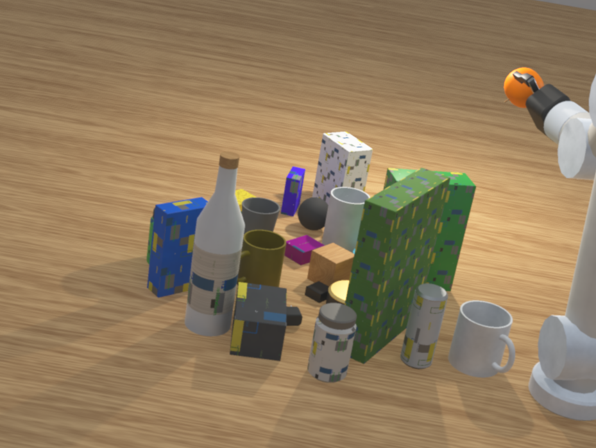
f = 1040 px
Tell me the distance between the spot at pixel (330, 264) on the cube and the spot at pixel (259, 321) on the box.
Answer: 0.28 m
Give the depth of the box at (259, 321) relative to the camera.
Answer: 1.61 m
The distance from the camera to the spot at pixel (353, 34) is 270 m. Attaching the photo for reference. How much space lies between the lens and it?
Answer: I think there's been a mix-up: it looks like 3.56 m, not 270 m.
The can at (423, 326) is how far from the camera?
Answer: 1.65 m
